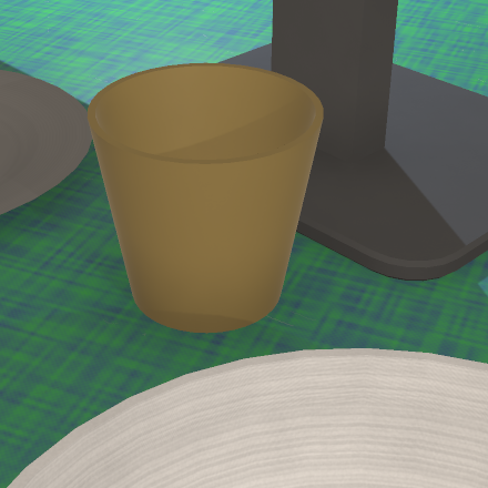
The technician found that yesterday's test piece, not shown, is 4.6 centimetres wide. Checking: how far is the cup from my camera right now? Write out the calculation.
Real size ≈ 7.5 cm
Endpoints: (101, 170), (298, 218)
Apparent size = sqrt((298 - 101)^2 + (218 - 170)^2) = 203 px
Focal length ≈ 1030 px
Depth = focal length * real size / apparent size = 1030 * 7.5 / 203 = 38.1 cm
